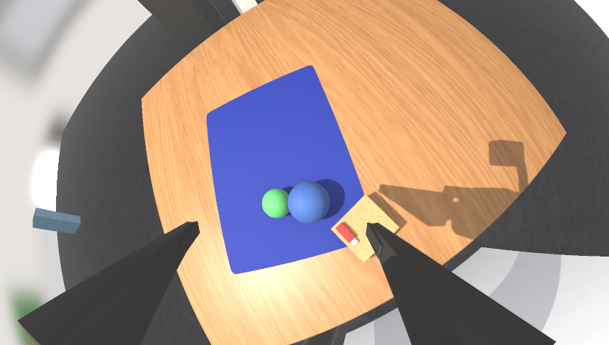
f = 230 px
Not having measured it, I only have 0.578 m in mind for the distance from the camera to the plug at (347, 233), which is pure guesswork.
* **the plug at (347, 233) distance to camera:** 0.275 m
